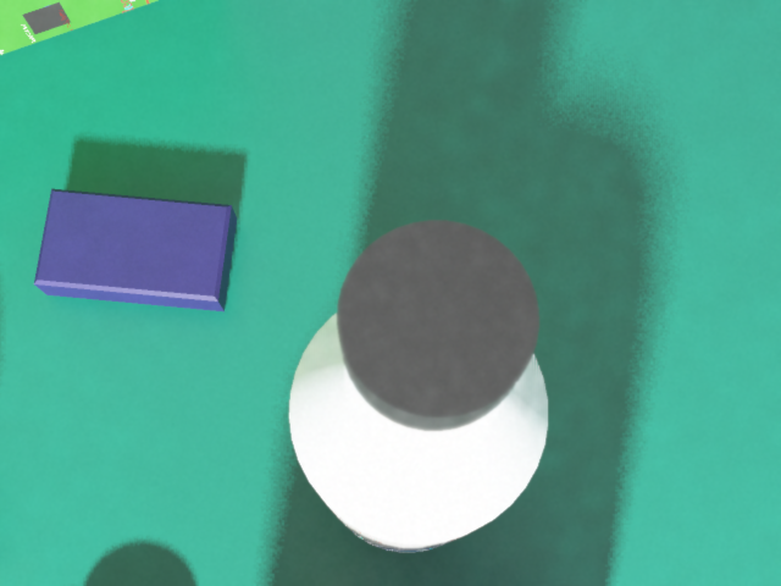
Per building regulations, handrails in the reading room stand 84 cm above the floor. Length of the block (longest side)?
6.7 cm
